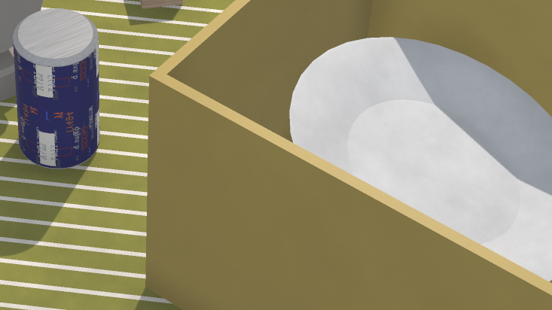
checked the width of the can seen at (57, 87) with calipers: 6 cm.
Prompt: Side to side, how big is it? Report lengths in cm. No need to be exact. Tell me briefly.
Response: From what you told me, 6 cm.

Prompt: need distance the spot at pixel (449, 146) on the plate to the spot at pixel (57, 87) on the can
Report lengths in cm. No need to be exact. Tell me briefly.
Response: Straight line: 28 cm.

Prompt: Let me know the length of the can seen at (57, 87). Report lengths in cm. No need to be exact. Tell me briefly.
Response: 12 cm.

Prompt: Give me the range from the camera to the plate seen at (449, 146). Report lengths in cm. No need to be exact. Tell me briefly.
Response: 111 cm from the camera.

